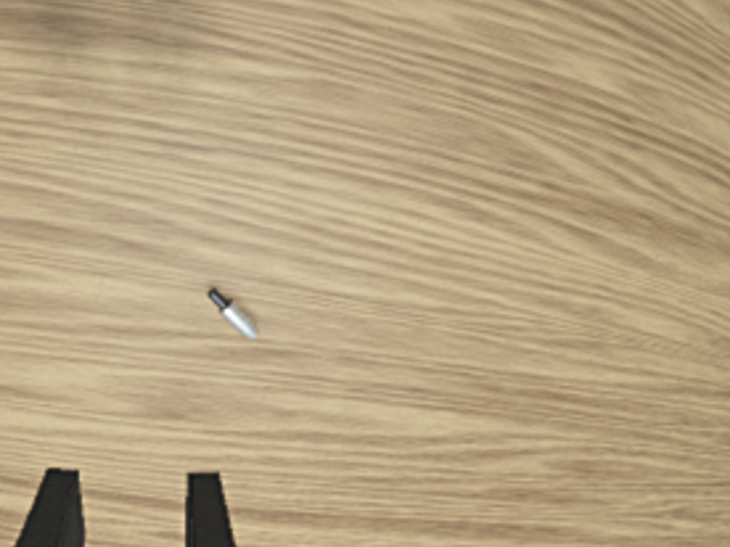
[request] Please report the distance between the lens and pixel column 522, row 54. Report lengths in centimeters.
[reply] ~31.2 centimeters.
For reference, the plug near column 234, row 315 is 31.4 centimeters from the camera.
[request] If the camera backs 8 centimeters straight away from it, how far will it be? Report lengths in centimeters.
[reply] 39.4 centimeters.
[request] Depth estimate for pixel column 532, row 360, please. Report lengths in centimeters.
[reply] ~38.5 centimeters.
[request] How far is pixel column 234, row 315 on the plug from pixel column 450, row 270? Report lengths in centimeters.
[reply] ~11.7 centimeters.
